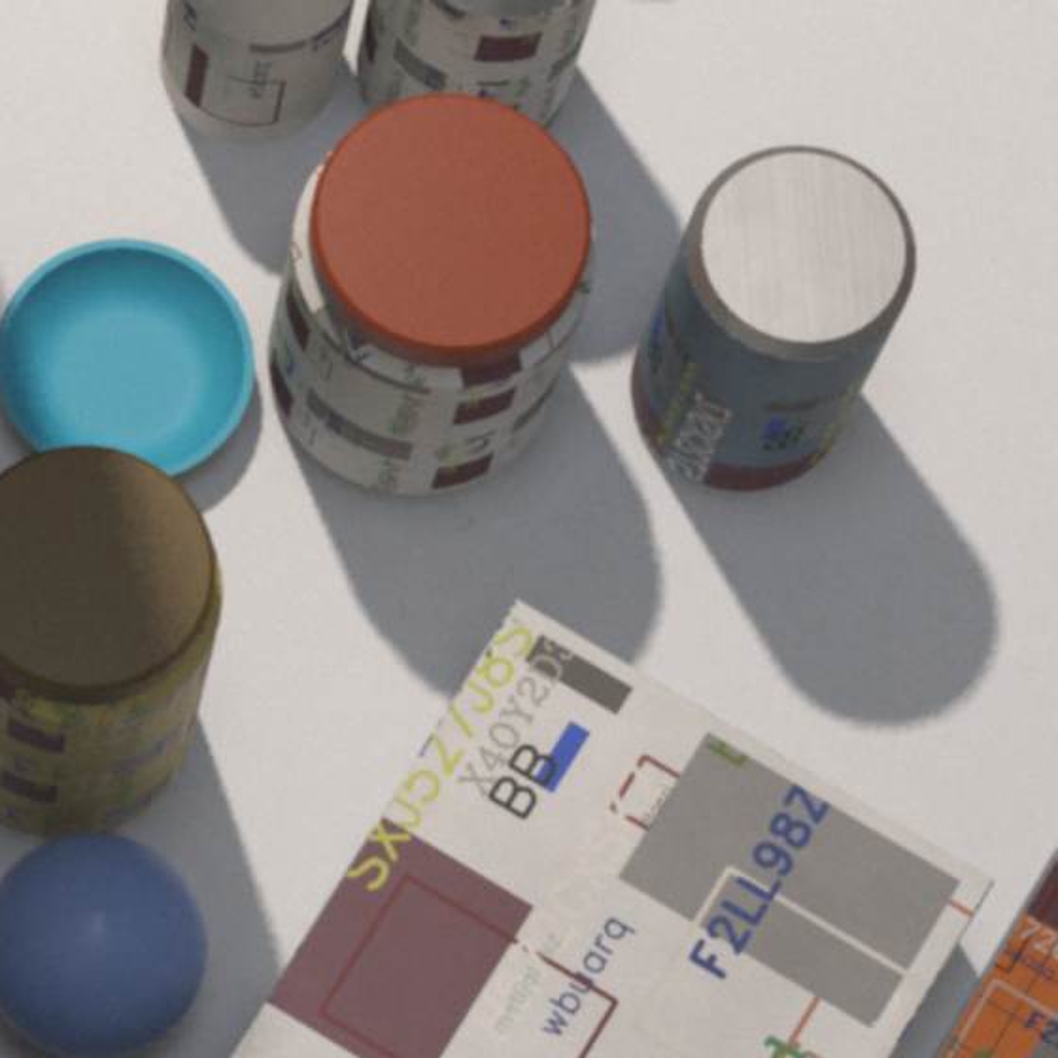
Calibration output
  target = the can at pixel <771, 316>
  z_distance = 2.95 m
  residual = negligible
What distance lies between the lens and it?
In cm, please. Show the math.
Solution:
Depth = 295.0 cm (as stated)
There's nothing to calculate: the depth is 295.0 cm.
